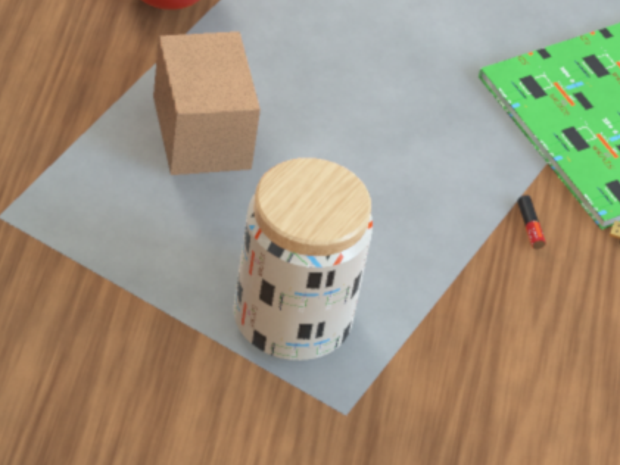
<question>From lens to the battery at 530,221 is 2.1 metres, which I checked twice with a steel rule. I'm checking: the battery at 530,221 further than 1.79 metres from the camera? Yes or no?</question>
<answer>Yes.</answer>
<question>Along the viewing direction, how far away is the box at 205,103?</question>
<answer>~2.05 metres.</answer>
